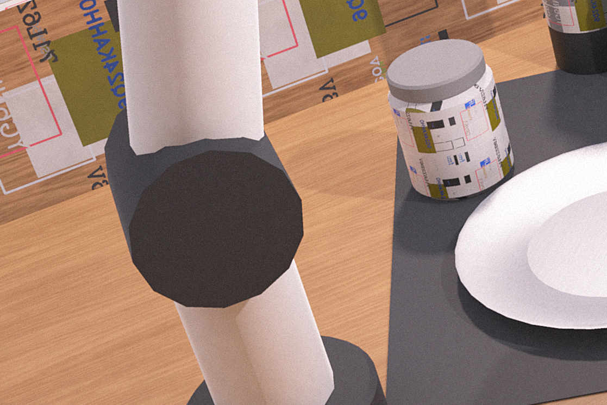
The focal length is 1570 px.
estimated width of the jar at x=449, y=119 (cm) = 8
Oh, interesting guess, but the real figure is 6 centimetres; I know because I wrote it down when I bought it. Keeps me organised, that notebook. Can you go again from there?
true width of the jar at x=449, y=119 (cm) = 6
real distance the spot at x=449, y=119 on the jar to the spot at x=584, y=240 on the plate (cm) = 10
